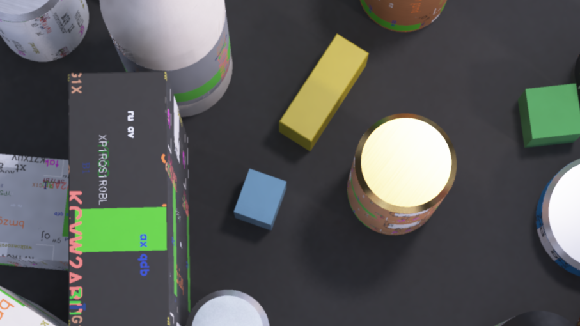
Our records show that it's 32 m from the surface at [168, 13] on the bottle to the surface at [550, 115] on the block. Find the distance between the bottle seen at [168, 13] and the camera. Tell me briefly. 91 centimeters, roughly.
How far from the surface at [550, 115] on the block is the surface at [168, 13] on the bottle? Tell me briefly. That 32 m doesn't fit this picture. I'd estimate 32 centimeters.
